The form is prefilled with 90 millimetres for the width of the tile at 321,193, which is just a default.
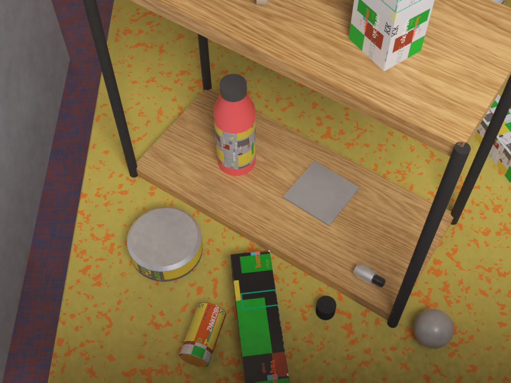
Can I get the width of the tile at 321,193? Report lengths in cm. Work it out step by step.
Distance: about 85.8 cm
Edges: (298, 178), (344, 207)
Size in the image = sqrt((344 - 298)^2 + (207 - 178)^2) = 54 px
Focal length: about 700 px
Real size = distance * size in the image / focal length = 85.8 * 54 / 700 = 6.6 cm
